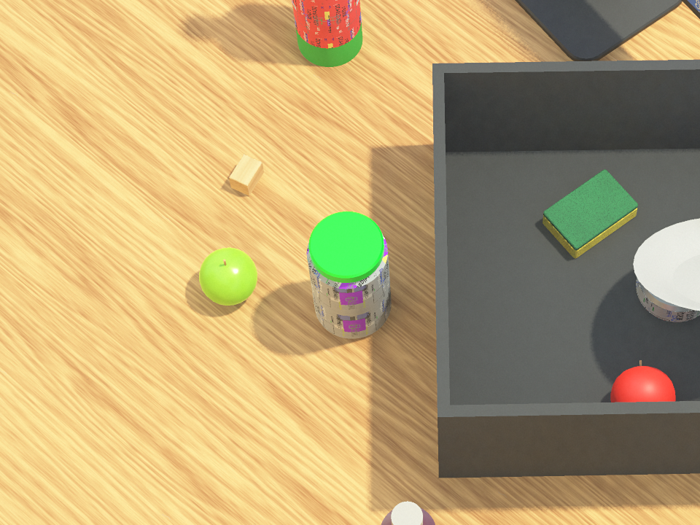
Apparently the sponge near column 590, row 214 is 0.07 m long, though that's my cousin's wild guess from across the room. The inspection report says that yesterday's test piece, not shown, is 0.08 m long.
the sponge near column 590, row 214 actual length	0.09 m.
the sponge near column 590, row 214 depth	2.08 m.
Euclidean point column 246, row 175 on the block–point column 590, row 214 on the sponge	0.38 m.
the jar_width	0.08 m.
